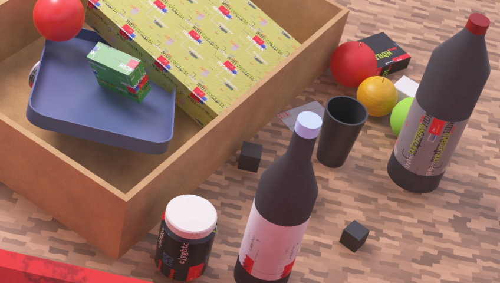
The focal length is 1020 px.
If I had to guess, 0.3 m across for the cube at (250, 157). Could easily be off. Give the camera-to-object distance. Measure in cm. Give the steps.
Physical span: about 3.1 cm
Endpoints: (240, 154), (260, 159)
Apparent span = sqrt((260 - 240)^2 + (159 - 154)^2) = 21 px
Distance = focal length * physical span / apparent span = 1020 * 3.1 / 21 = 150.6 cm
